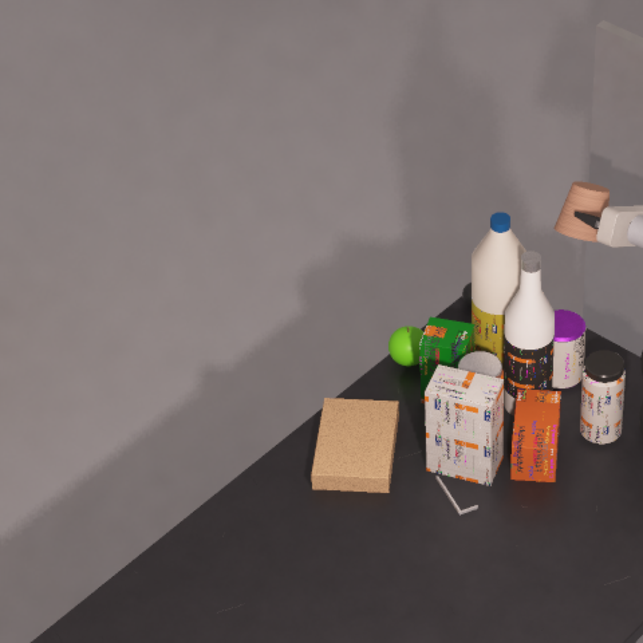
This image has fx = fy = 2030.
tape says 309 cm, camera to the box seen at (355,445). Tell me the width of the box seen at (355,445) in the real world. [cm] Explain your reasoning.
Depth ≈ 309.0 cm, as given
Opposite edges: (318, 440), (394, 449)
Size in the image = √((394 - 318)² + (449 - 440)²) = 77 px
Physical size = depth · size in the image / focal length = 309.0 · 77 / 2030 = 11.7 cm
